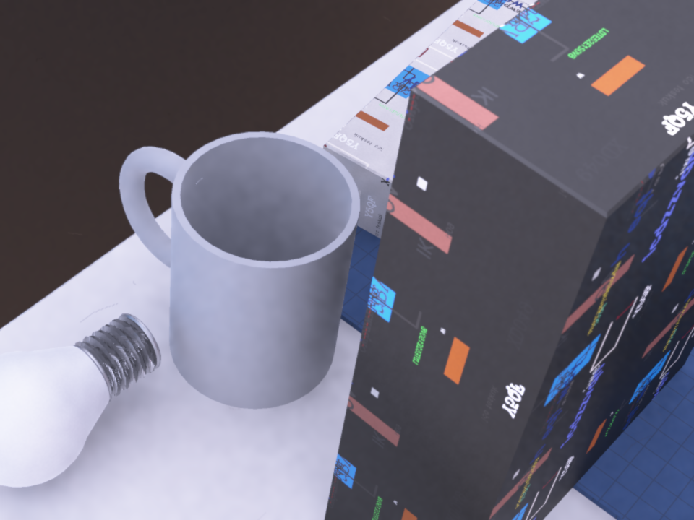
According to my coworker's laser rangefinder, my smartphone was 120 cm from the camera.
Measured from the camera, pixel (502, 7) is 64.3 cm away.
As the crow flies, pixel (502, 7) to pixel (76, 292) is 25.8 cm.
